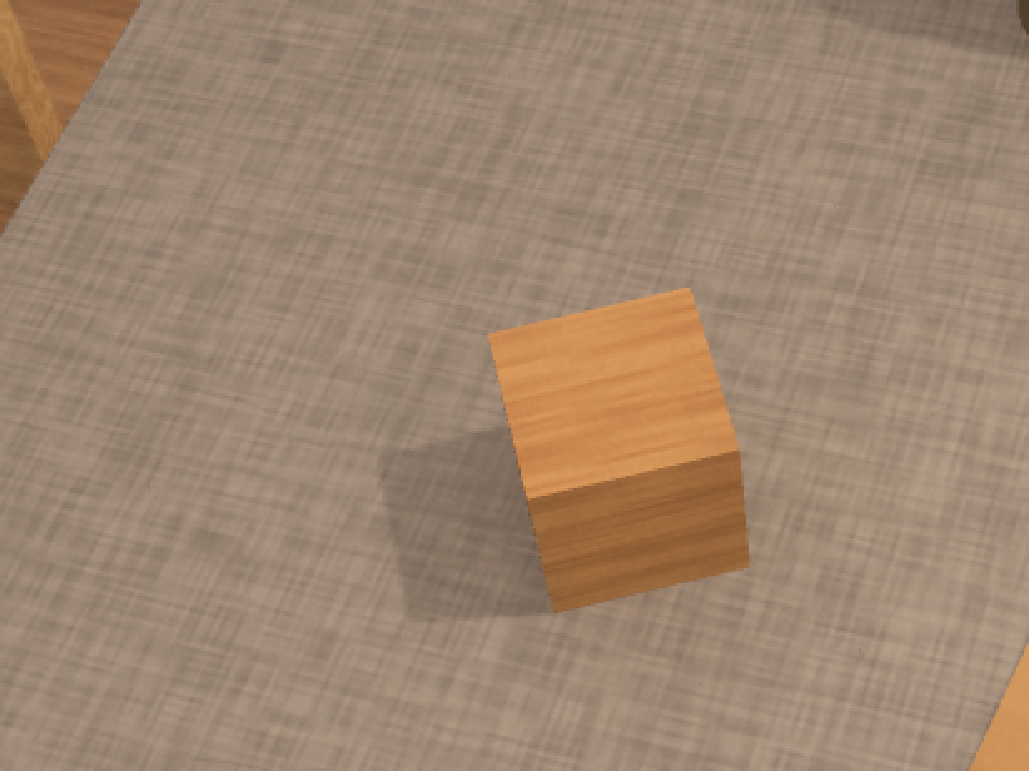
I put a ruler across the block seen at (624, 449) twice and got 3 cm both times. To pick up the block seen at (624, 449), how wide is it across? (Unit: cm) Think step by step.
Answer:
Actual size = 3.0 cm (given)
There's nothing to calculate: the width is 3.0 cm.
